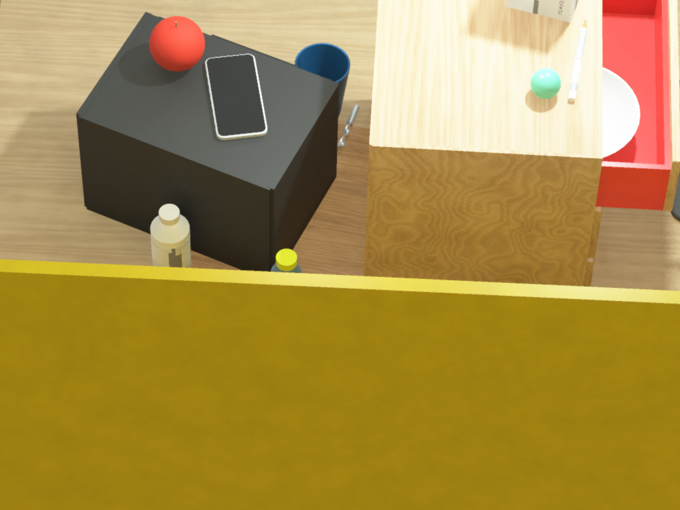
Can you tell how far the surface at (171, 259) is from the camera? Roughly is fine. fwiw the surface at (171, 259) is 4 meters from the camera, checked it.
4 meters
